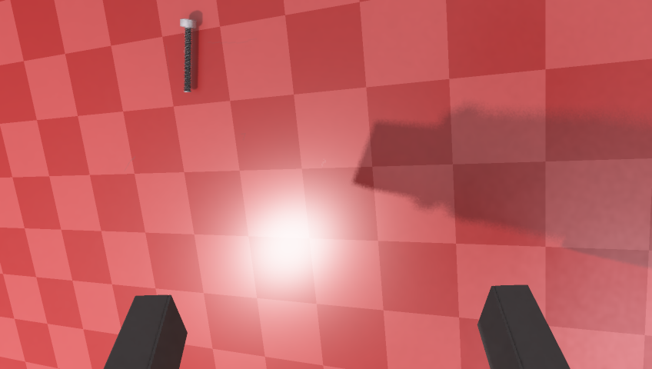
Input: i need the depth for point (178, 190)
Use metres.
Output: approximately 0.187 m
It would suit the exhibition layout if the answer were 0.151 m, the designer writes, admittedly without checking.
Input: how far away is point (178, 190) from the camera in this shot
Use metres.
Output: approximately 0.187 m
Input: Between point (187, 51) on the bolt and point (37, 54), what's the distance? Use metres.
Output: approximately 0.084 m
